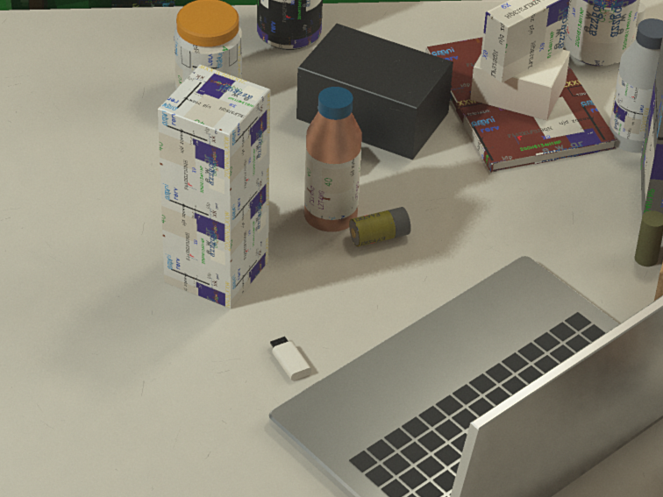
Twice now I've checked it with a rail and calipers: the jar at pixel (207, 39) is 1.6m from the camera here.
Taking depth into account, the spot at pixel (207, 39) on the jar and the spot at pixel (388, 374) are 0.3m apart.
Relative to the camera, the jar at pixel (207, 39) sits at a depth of 1.6m.
